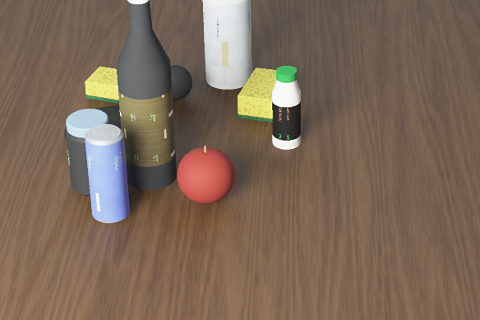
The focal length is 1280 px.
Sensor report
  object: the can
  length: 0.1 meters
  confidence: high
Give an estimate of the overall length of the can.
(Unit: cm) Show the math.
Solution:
Actual span = 10.0 cm (from the question)
No estimate is needed, so the answer is 10.0 cm.
